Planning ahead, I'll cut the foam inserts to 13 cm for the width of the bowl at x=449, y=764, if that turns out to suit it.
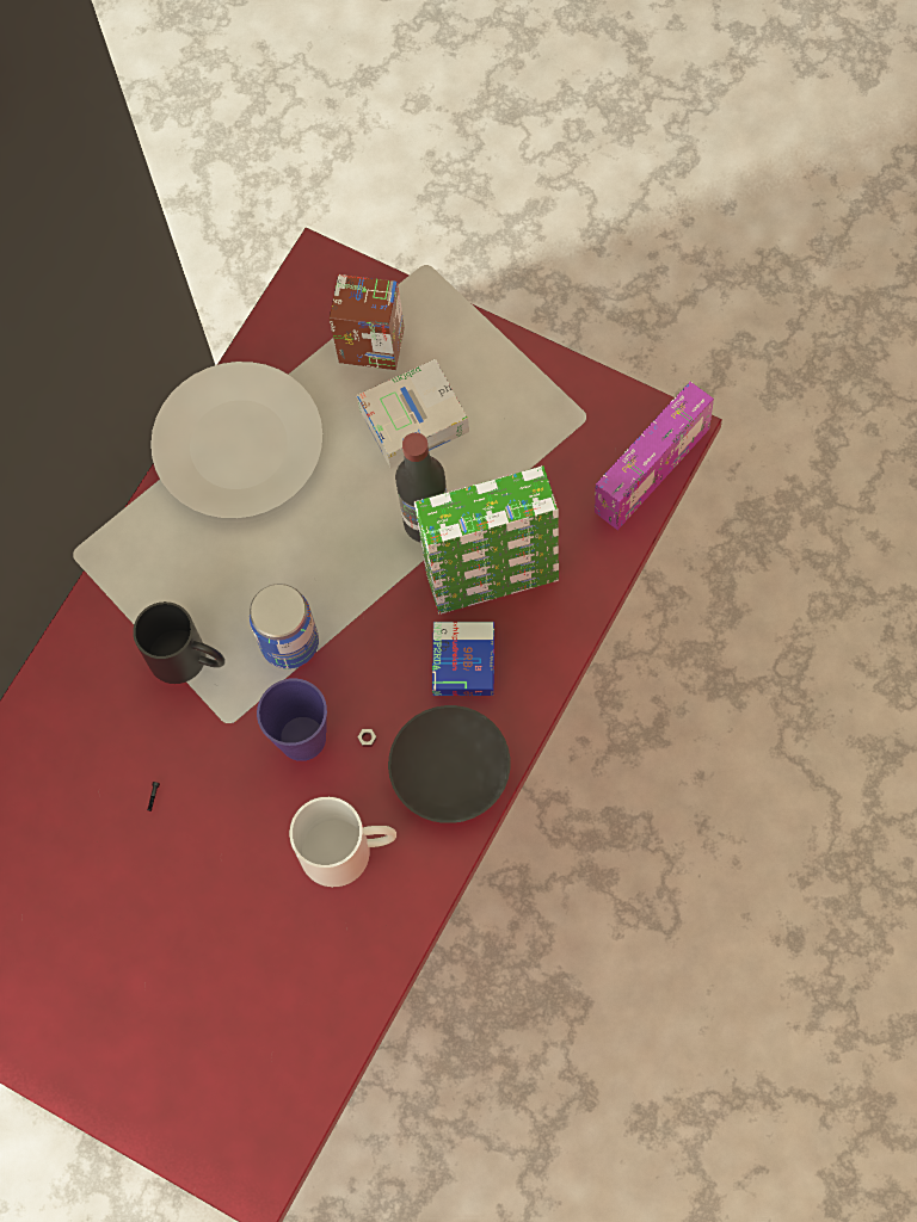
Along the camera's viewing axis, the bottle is 247 cm out.
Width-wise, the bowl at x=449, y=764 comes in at 14 cm.
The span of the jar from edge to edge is 7 cm.
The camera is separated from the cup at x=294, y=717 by 255 cm.
